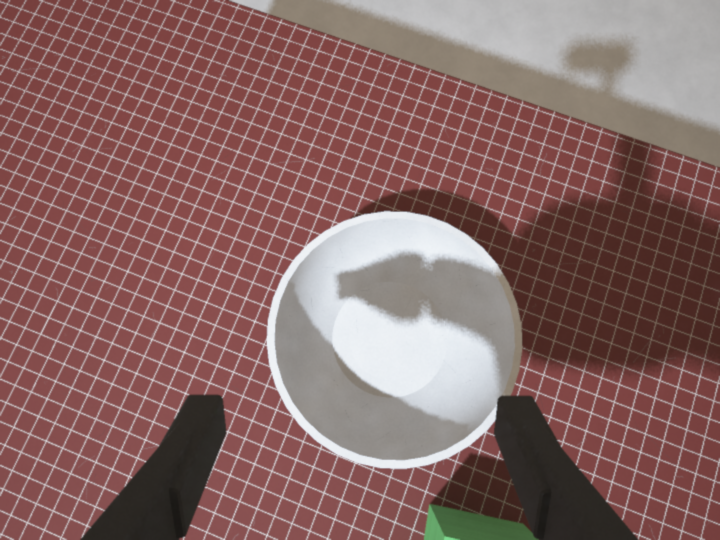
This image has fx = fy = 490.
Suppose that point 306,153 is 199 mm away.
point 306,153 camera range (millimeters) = 199
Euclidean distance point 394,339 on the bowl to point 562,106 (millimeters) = 712
